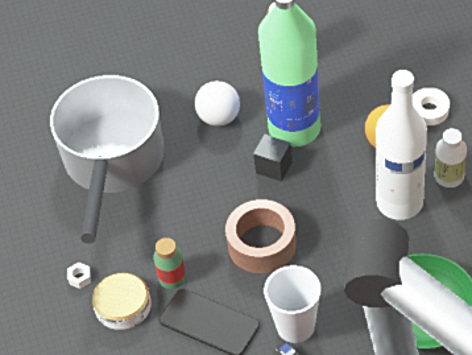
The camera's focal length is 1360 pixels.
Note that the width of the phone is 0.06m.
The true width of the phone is 0.06m.
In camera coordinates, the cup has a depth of 1.96m.
